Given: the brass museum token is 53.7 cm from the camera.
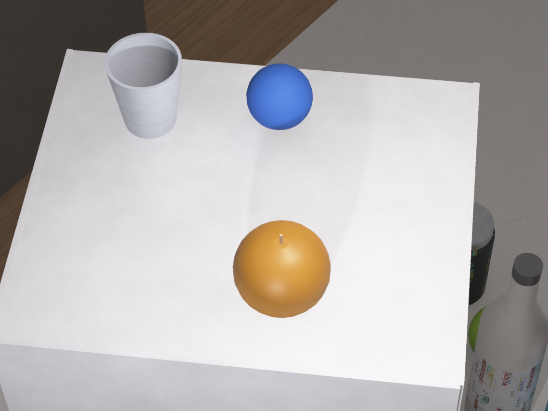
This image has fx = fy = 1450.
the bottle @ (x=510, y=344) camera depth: 153.4 cm.
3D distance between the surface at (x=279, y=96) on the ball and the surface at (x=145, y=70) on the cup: 12.7 cm.
